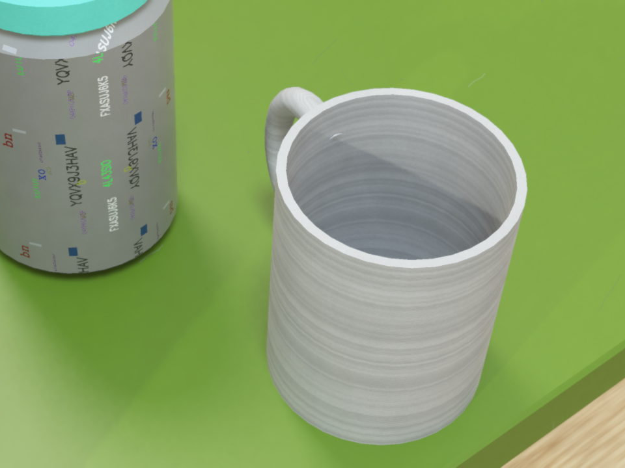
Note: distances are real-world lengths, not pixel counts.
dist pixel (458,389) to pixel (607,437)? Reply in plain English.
A string stretched from pixel (458,389) to pixel (607,437) would measure 1056 millimeters.
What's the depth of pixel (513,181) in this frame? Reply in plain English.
The range from the camera to pixel (513,181) is 419 millimeters.
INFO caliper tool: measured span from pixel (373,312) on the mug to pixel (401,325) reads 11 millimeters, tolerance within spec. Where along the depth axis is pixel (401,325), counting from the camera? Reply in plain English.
The range from the camera to pixel (401,325) is 445 millimeters.
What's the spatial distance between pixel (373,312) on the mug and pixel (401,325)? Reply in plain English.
The 3D distance between pixel (373,312) on the mug and pixel (401,325) comes to 11 millimeters.
